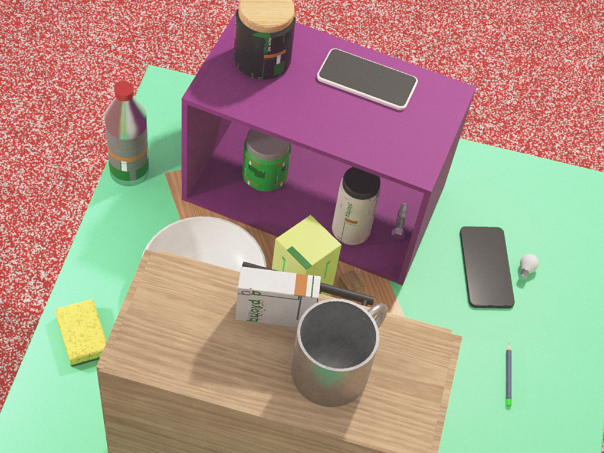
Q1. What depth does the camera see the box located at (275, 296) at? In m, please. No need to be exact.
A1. 1.3m

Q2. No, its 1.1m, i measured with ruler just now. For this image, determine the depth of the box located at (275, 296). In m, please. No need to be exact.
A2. 1.1m

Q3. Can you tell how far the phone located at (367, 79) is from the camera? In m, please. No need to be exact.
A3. 1.5m

